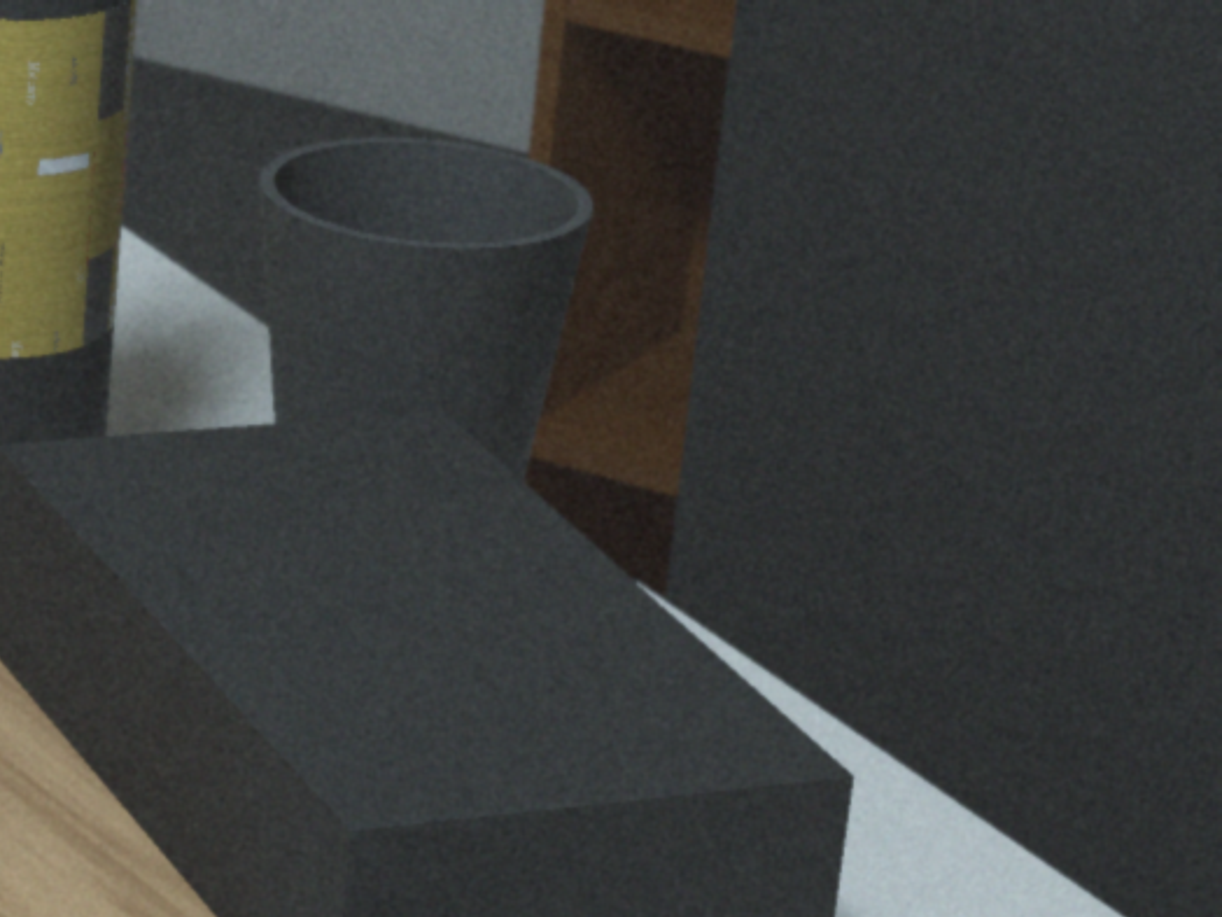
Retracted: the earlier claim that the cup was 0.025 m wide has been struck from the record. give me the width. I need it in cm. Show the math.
Distance ≈ 113.2 cm
Endpoints: (263, 256), (560, 327)
Size in the image = √((560 − 263)² + (327 − 256)²) = 305 px
Focal length ≈ 5310 px
True size = distance × size in the image / focal length = 113.2 × 305 / 5310 = 6.5 cm
